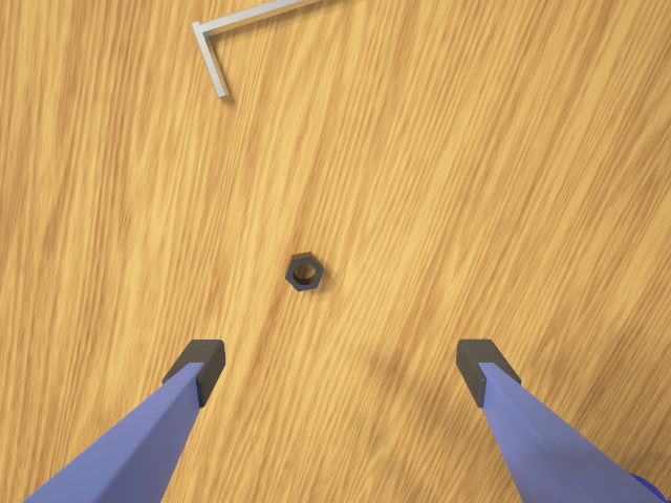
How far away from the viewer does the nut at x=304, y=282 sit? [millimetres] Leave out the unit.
185
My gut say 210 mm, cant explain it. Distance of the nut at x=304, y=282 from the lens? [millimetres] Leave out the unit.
185
